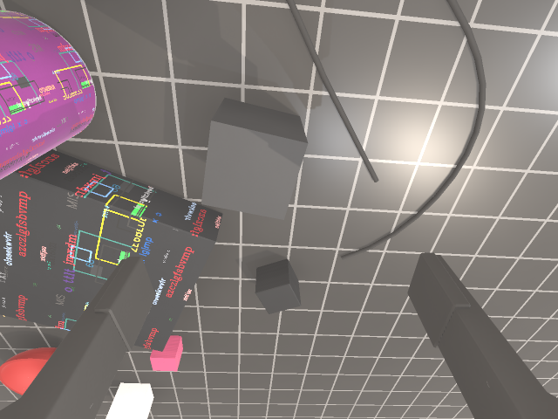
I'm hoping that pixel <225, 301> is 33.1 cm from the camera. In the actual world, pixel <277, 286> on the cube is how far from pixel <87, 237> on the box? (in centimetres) 13.6 cm.
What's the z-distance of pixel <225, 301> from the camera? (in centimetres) 27.7 cm.
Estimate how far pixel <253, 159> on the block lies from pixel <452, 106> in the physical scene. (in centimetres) 13.3 cm.
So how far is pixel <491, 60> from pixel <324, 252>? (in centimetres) 16.9 cm.
